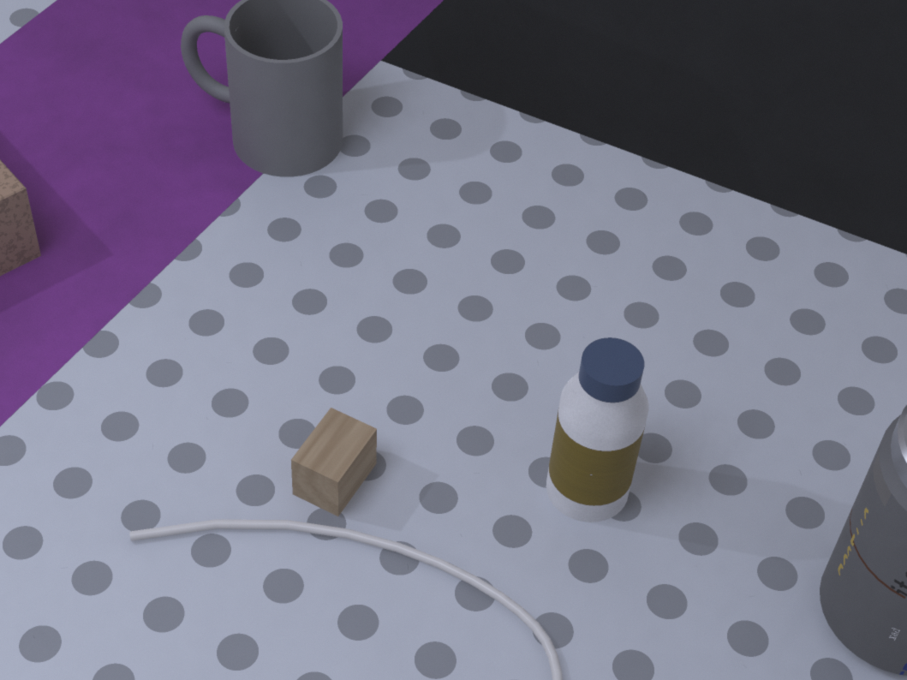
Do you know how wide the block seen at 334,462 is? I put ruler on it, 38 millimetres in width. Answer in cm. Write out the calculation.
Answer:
Physical size ≈ 3.8 cm (your figure)
So the width is 3.8 cm.
